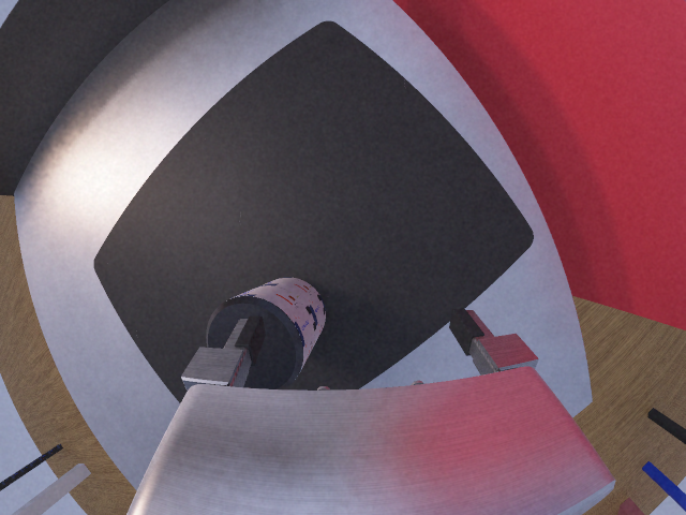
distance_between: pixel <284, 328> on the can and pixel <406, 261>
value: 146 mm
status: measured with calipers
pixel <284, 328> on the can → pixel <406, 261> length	146 mm
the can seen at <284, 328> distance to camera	172 mm
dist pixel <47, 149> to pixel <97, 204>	275 mm
